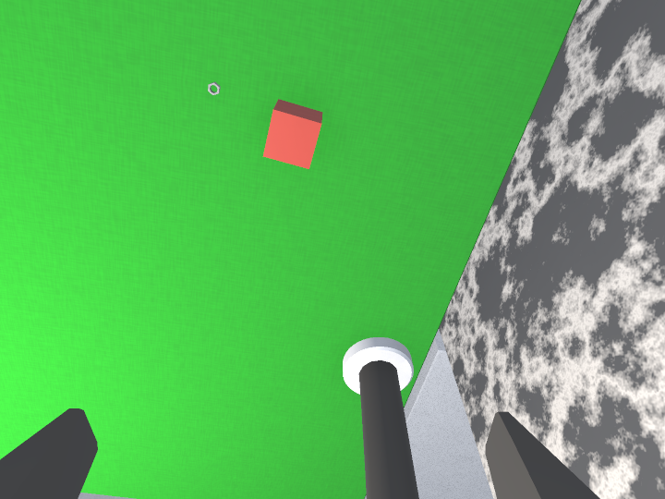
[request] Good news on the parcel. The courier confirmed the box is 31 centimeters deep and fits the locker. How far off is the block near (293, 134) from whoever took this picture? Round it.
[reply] approx. 37 centimeters
